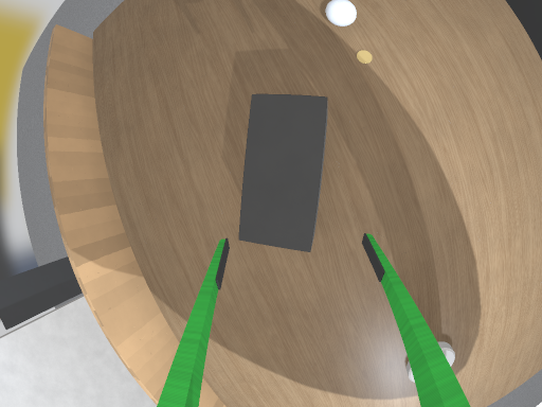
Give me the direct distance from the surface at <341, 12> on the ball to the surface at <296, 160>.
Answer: 8.1 in
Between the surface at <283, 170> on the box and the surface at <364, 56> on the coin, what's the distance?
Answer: 7.7 in
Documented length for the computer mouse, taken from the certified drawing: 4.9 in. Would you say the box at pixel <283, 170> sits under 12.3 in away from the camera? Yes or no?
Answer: yes
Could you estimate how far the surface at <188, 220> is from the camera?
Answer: 12.9 in
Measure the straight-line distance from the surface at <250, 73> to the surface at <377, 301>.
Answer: 14.3 in
